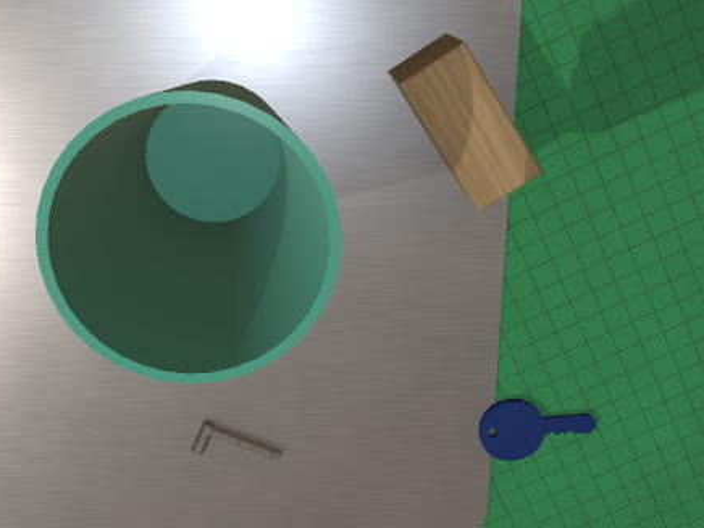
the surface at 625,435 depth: 0.411 m.
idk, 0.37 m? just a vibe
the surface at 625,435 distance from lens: 0.411 m.
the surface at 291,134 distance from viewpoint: 0.246 m.
